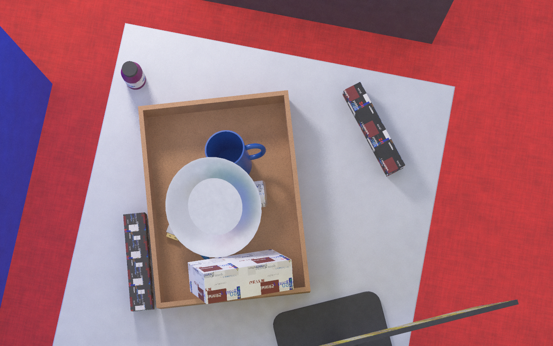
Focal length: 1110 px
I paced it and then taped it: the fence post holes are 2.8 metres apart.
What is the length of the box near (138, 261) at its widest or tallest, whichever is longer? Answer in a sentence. The longest visible dimension of the box near (138, 261) is 0.19 metres.
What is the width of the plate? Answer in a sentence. The width across the plate works out to 0.2 metres.
